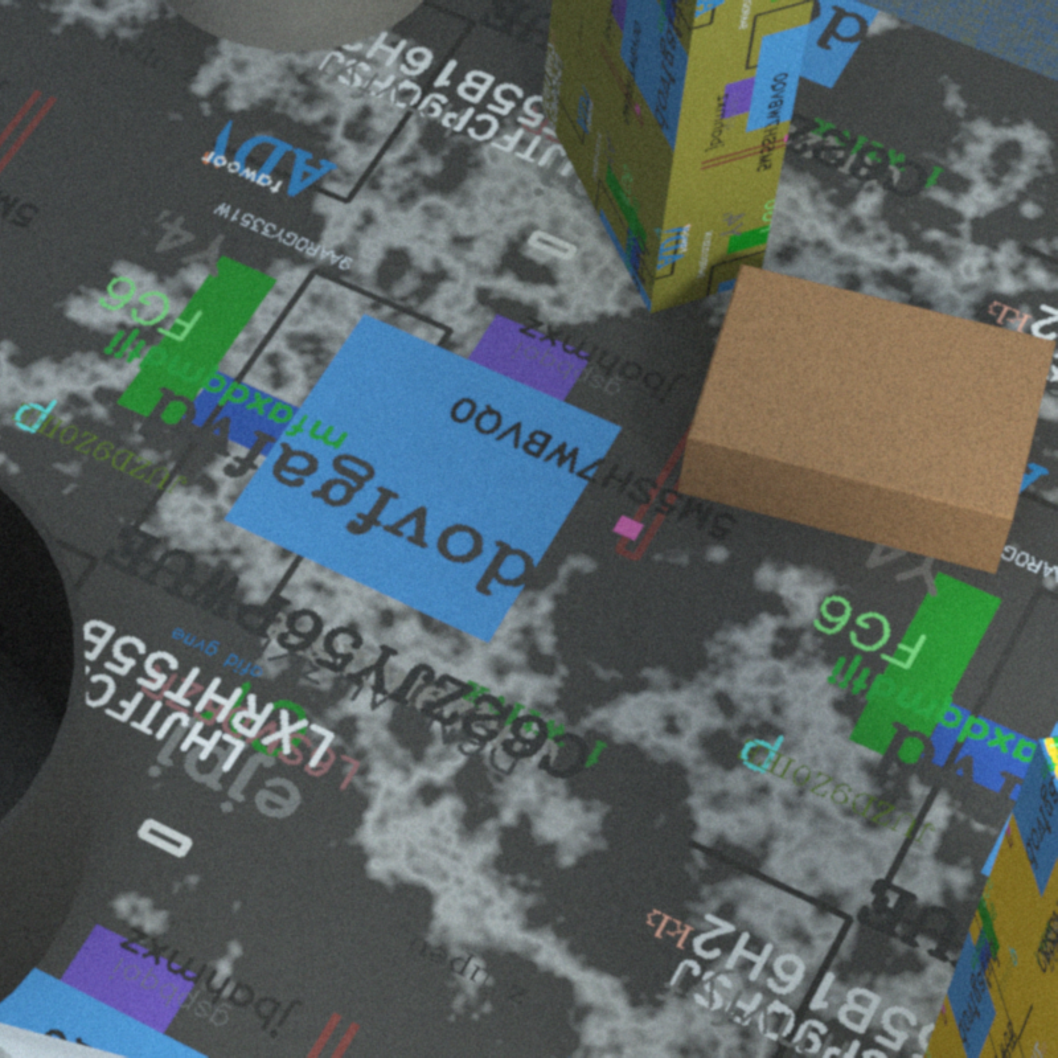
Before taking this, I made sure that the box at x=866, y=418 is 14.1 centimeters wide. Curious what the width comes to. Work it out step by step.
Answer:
Actual size = 14.1 cm (from the question)
No estimate is needed, so the answer is 14.1 cm.
